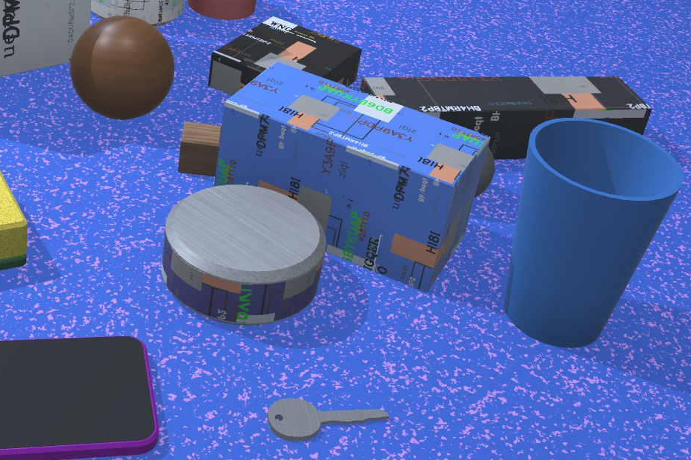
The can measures 3.2 inches across.
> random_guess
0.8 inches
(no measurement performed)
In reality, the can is 3.2 inches wide.
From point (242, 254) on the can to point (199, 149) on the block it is 5 inches.
